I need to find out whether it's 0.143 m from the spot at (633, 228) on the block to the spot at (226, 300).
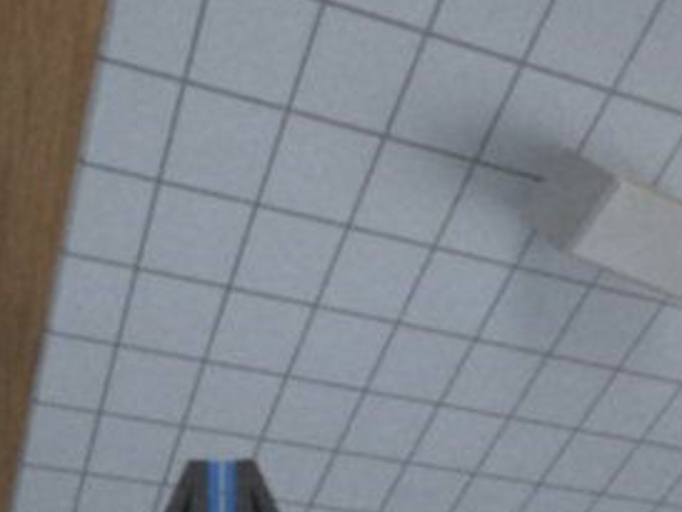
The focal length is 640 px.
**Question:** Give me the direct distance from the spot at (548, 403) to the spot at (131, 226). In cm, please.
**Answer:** Approx. 16cm.

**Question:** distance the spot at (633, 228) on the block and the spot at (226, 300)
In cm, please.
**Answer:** Approx. 11.2cm.

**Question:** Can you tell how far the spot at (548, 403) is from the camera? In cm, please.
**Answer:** Approx. 24.2cm.

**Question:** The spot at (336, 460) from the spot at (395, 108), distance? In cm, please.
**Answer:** Approx. 12.9cm.

